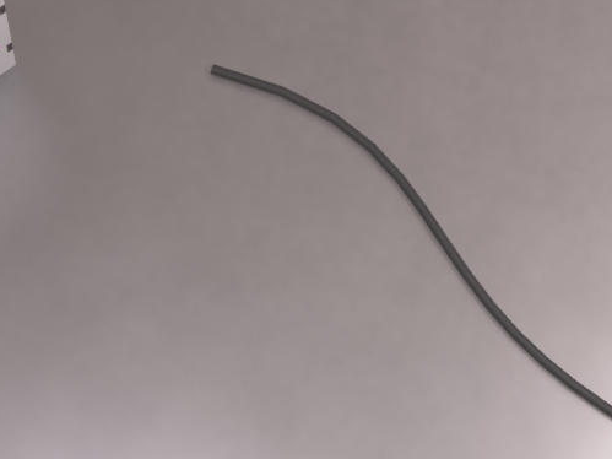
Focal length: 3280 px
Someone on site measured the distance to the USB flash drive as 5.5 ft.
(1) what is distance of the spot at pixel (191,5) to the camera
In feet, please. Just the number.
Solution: 5.2
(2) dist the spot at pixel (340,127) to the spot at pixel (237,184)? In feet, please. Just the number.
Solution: 0.2
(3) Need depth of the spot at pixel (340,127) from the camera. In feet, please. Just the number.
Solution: 5.2
